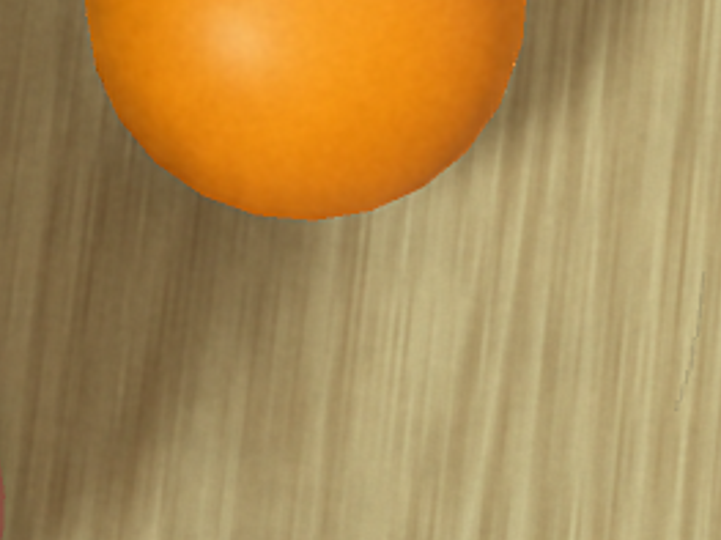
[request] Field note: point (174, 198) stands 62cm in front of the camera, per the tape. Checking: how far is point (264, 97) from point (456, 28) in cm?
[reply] About 3cm
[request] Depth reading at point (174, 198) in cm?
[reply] 62cm
